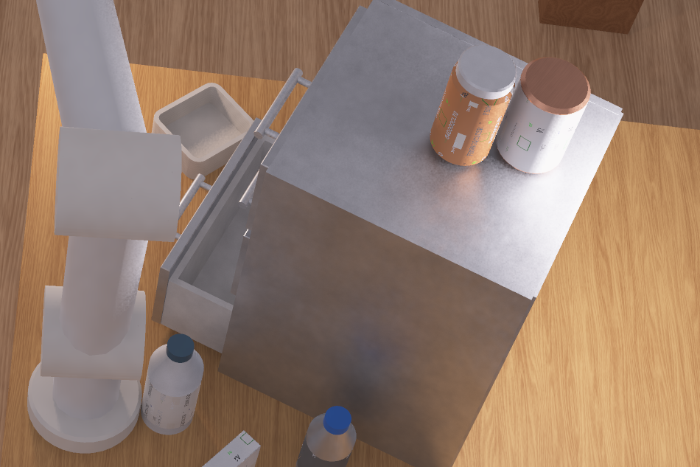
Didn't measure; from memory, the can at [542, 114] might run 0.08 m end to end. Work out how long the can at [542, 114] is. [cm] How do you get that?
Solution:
Depth ≈ 190.1 cm
Edge pixels: (521, 170), (565, 60)
Span in the image = sqrt((565 - 521)^2 + (170 - 60)^2) = 118 px
Focal length ≈ 1830 px
True span = depth * span in the image / focal length = 190.1 * 118 / 1830 = 12.3 cm
